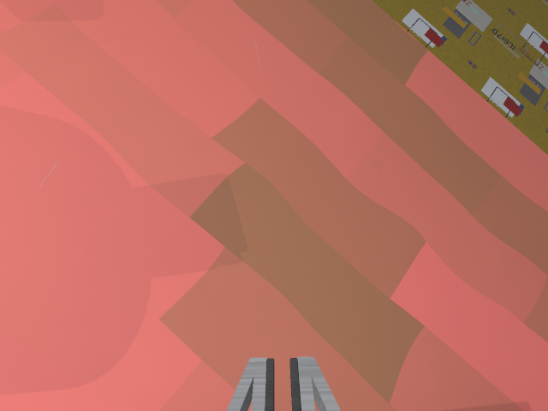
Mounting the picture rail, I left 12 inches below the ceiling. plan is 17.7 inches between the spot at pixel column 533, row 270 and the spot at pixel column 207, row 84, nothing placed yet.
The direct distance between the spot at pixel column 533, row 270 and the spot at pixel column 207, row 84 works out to 7.8 inches.
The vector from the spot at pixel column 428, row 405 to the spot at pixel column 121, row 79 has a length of 8 inches.
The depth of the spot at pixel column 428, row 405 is 5.4 inches.
